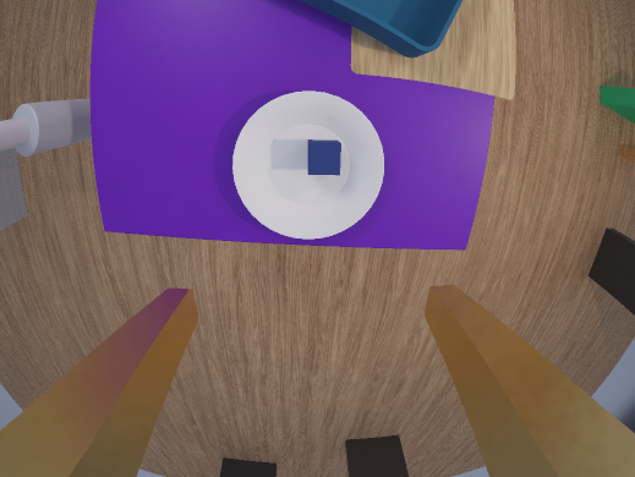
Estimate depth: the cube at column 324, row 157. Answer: around 30.9 centimeters
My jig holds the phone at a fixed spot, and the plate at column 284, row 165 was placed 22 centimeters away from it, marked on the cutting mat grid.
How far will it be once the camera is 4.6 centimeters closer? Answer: 17.4 centimeters
